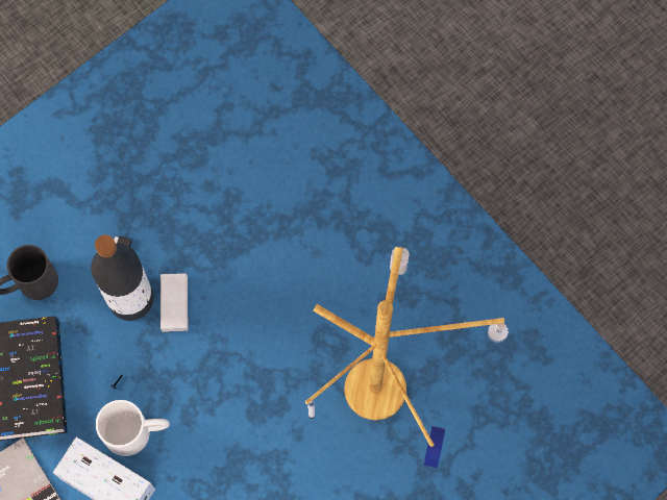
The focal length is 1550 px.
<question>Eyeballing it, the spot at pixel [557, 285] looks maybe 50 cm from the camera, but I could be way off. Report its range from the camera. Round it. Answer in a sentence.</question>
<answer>It's about 337 cm away.</answer>
